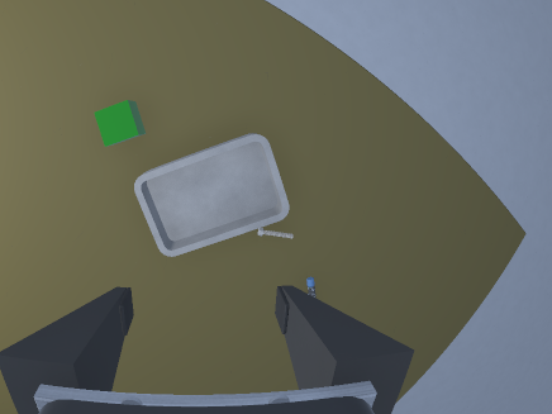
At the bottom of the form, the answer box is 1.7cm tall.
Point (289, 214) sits 44.7cm from the camera.
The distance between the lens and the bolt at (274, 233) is 44.2cm.
